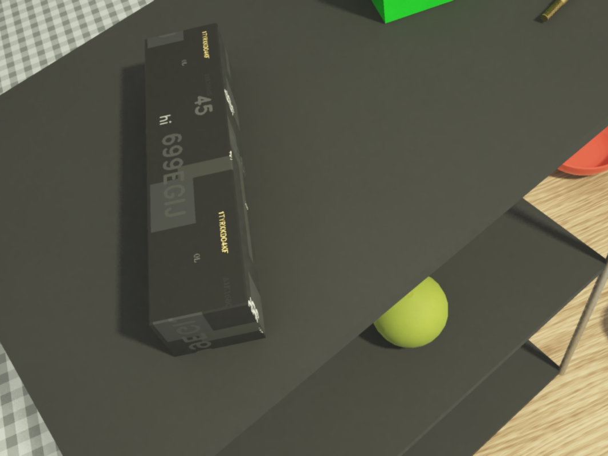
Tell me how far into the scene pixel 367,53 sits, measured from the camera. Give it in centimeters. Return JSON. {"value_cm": 39.6}
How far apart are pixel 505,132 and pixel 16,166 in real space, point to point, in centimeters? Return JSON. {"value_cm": 28.2}
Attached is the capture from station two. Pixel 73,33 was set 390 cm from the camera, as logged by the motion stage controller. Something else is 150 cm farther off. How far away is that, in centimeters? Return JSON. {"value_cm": 540}
